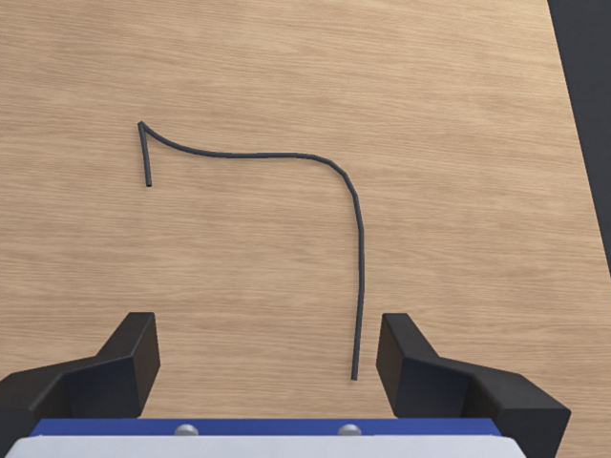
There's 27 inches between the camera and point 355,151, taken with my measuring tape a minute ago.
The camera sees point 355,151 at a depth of 27 inches.
